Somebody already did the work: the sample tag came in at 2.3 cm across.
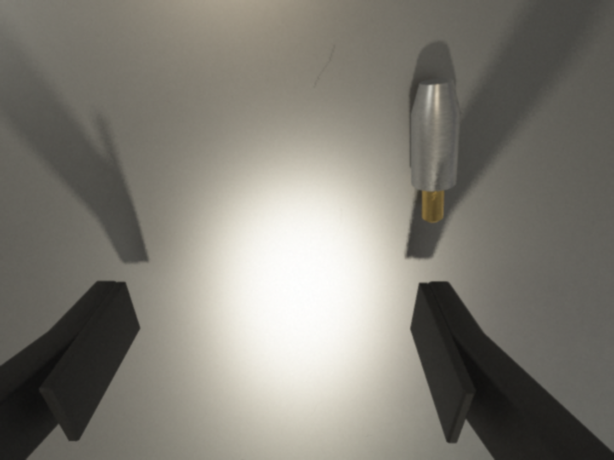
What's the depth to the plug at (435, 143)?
Approx. 8.3 cm
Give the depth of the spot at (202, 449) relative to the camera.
Approx. 16.5 cm
